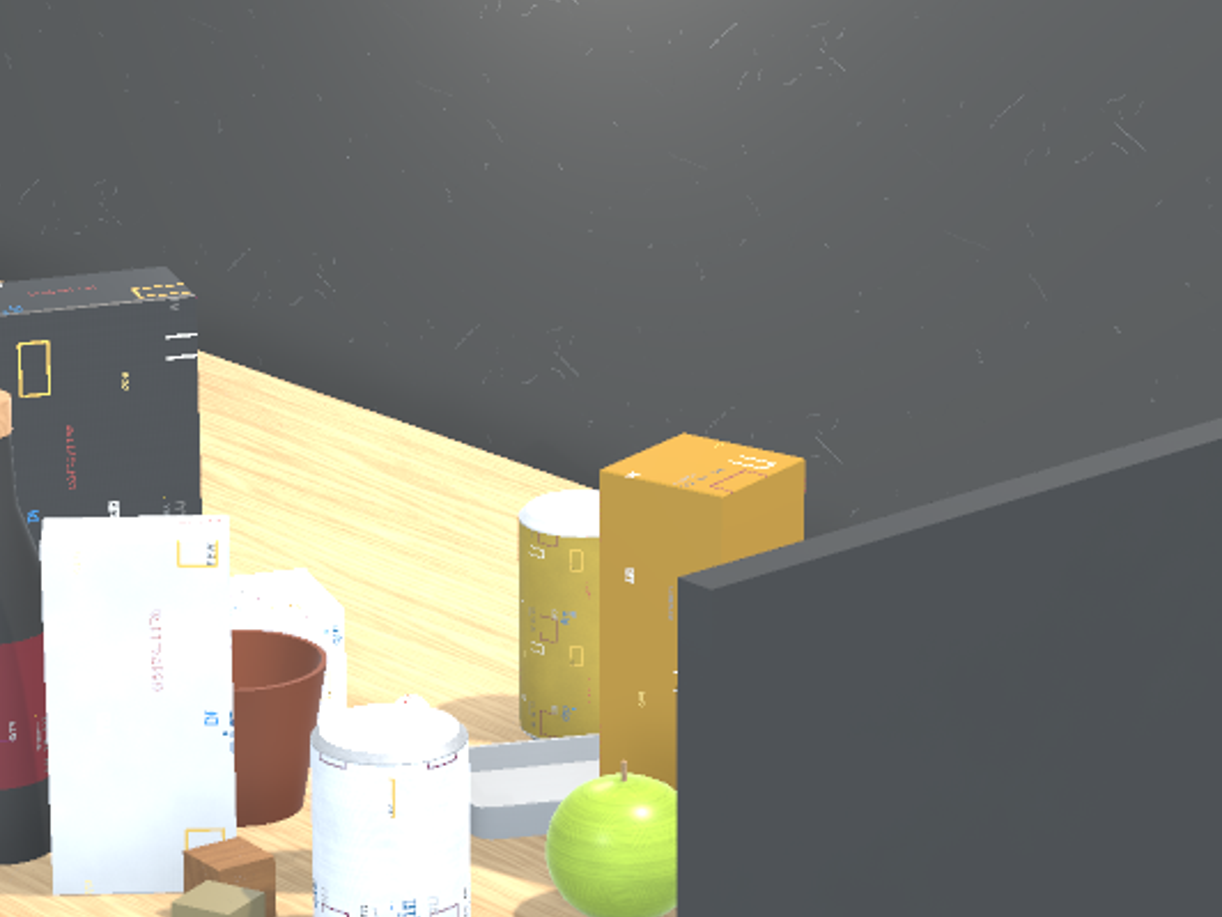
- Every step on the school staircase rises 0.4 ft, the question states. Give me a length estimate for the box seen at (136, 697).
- I'd say 0.6 ft.
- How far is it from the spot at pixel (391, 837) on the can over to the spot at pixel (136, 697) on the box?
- I'd say 0.5 ft.
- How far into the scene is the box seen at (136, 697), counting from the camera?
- Estimated at 9.2 ft.
